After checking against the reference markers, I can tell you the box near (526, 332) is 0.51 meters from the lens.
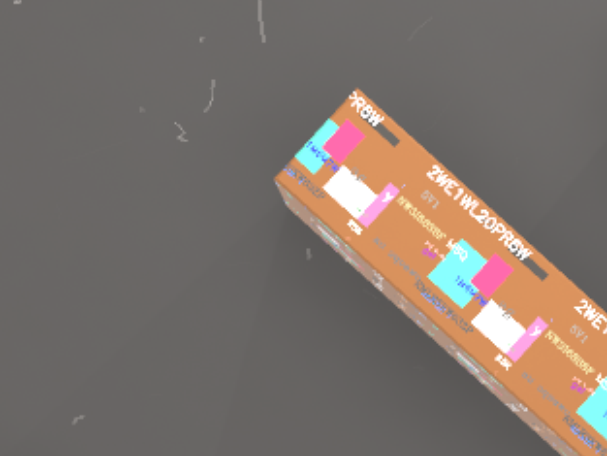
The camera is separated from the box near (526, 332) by 0.51 meters.
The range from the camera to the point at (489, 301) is 0.51 meters.
